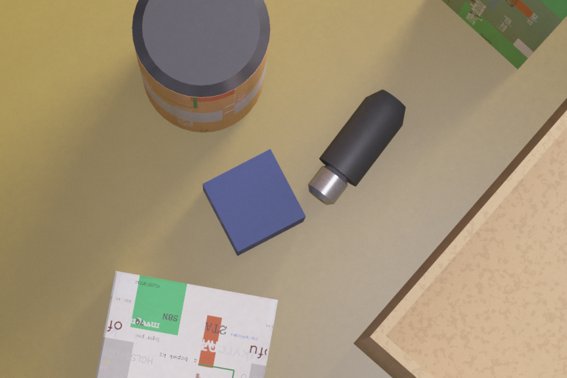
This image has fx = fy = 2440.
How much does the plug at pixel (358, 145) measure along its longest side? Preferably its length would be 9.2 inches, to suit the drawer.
2.2 inches.
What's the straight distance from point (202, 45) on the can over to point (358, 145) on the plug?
5.3 inches.
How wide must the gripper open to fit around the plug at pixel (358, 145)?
0.8 inches.
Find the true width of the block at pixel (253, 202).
1.3 inches.
